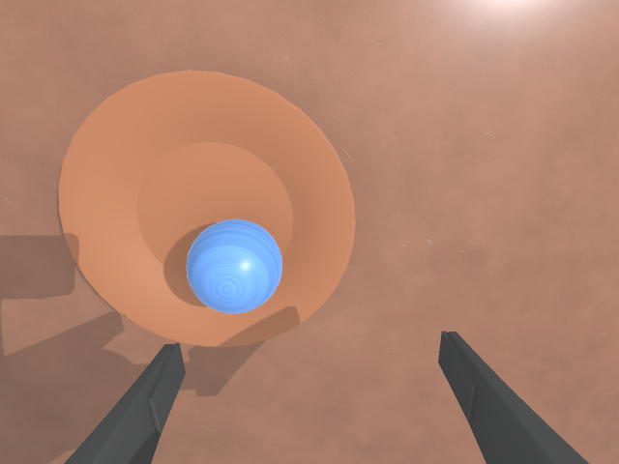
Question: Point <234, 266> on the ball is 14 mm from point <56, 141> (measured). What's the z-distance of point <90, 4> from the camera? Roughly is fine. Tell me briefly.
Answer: Close to 20 cm.

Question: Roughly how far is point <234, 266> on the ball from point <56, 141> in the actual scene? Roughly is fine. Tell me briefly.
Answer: It looks closer to 14 cm, so I'd double-check that 14 mm.

